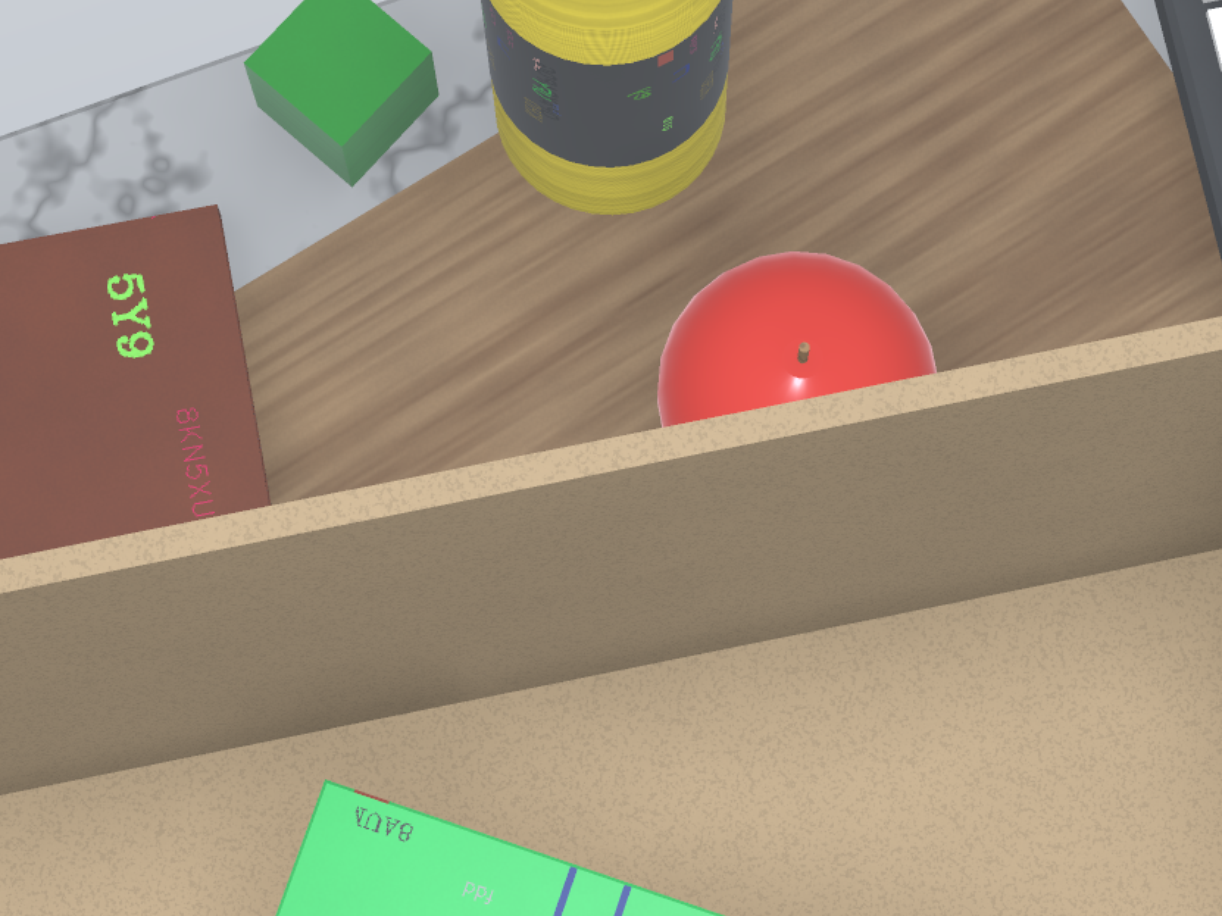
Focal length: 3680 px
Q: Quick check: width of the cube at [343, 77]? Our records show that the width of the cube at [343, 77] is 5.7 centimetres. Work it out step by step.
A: Real span ≈ 5.7 cm (given)
Answer: 5.7 cm
